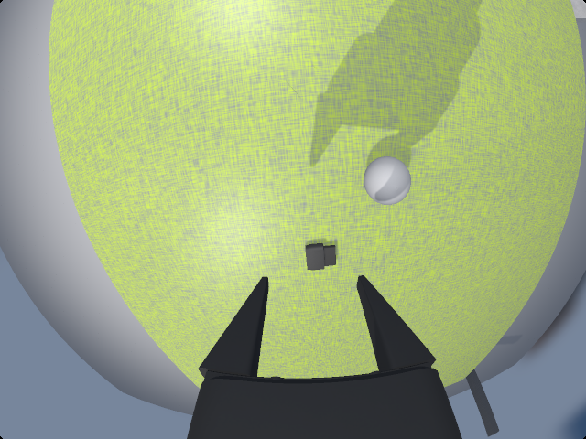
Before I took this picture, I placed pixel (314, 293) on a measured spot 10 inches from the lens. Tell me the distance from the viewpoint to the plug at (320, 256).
~8.6 inches
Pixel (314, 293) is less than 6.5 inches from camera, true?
No
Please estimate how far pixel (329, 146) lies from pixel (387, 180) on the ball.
~2.2 inches
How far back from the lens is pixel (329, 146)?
~7.1 inches
